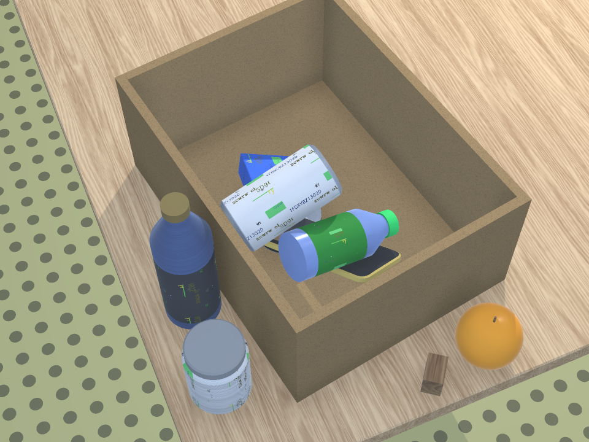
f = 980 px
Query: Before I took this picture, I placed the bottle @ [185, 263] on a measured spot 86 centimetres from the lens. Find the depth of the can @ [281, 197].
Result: 86.4 centimetres.
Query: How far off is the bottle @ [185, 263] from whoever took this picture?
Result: 86 centimetres.
